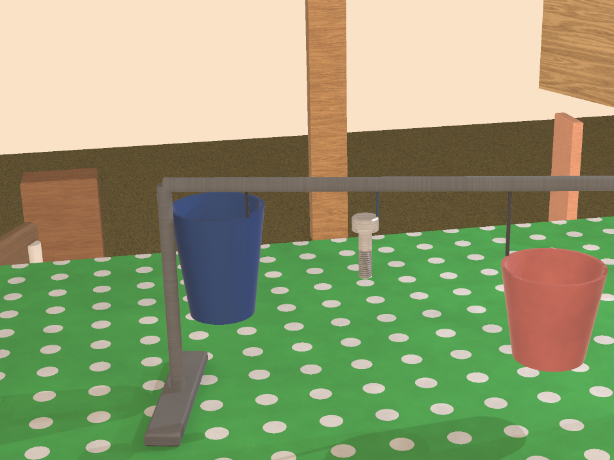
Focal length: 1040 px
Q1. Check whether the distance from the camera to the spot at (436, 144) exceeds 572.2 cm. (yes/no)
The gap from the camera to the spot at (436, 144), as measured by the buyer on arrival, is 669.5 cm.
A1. Yes.

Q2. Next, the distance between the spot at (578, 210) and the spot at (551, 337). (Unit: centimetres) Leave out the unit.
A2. 449.4

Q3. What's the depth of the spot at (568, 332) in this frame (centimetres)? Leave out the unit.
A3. 104.7

